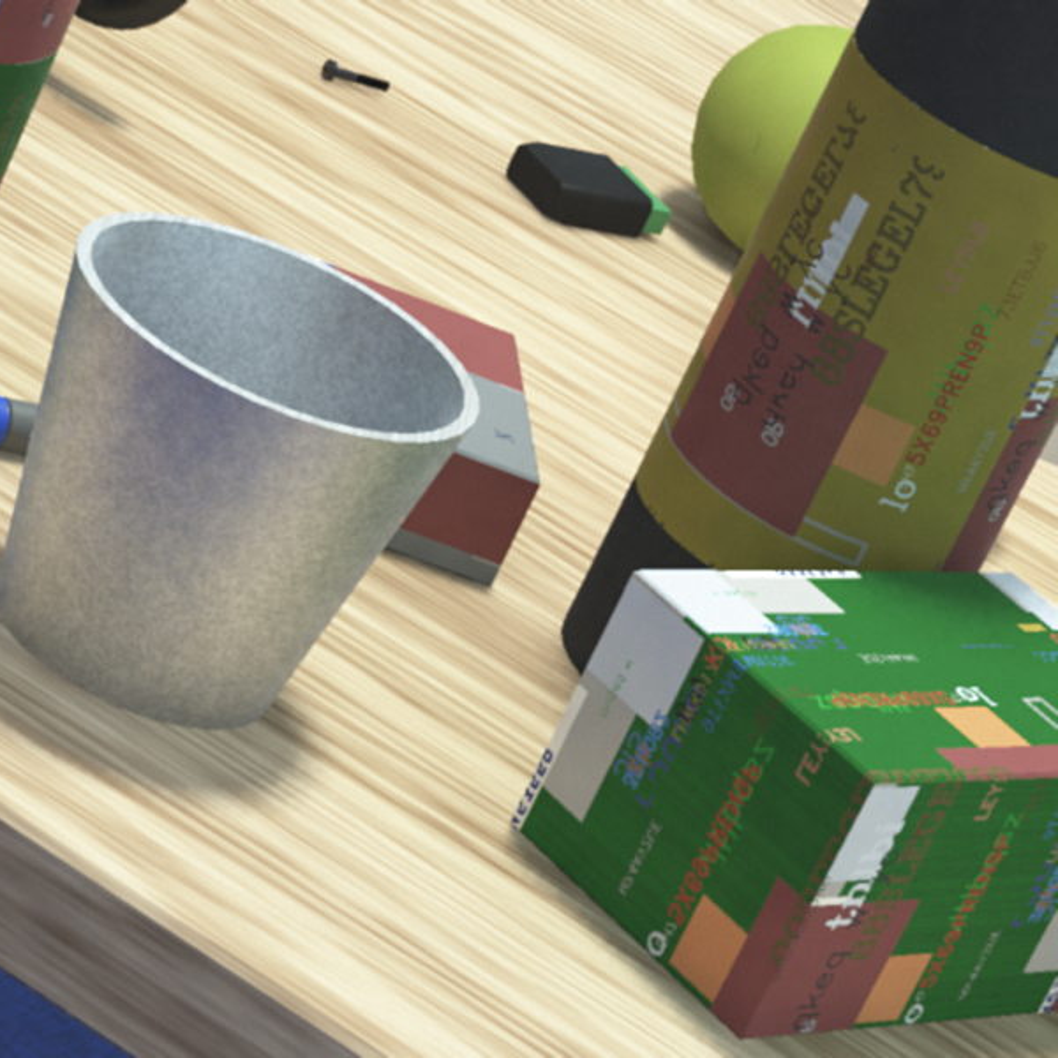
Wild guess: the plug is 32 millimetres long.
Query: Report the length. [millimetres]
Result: 43 millimetres
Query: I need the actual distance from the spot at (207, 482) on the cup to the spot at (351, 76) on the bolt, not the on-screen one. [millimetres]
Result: 430 millimetres
